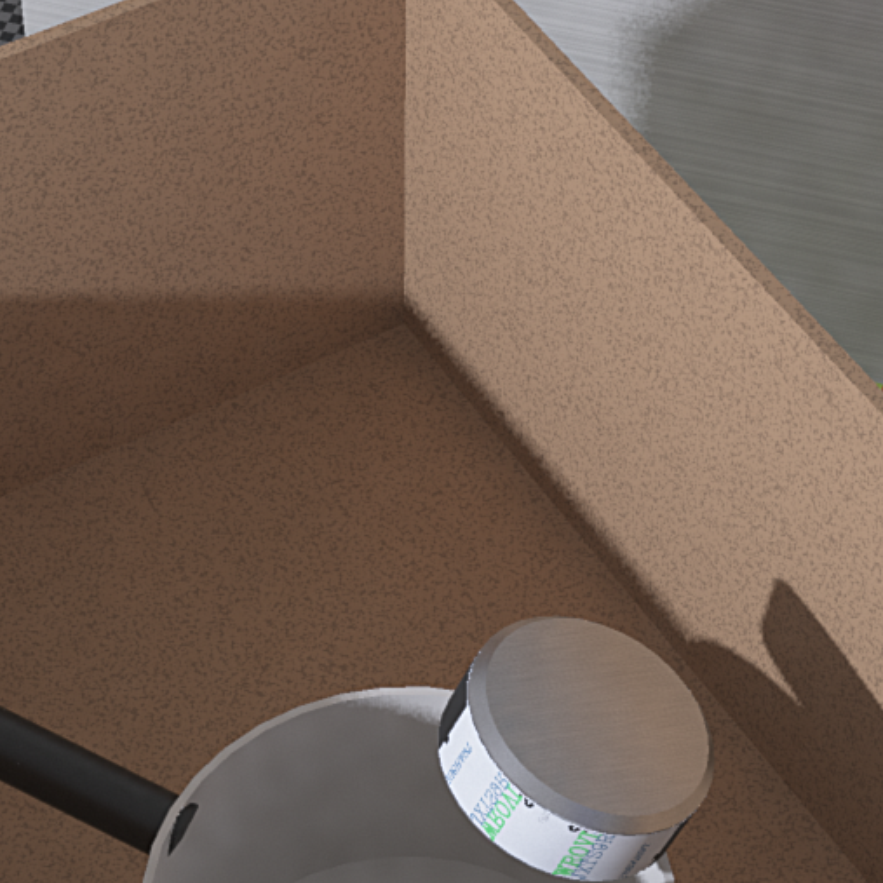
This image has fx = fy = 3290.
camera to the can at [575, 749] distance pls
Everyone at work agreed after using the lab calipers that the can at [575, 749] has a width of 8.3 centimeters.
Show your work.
True size = 8.3 cm, as given
Endpoints: (466, 672), (683, 826)
Size in pixels = √((683 − 466)² + (826 − 672)²) = 266 px
Depth = focal length × true size ÷ size in pixels = 3290 × 8.3 ÷ 266 = 102.7 cm
